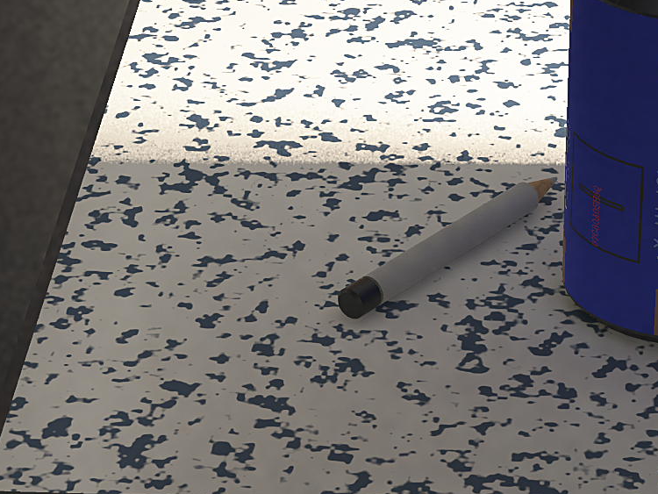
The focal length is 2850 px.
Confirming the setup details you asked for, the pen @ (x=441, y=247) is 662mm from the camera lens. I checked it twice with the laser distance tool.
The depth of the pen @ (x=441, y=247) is 662mm.
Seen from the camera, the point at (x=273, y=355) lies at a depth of 633mm.
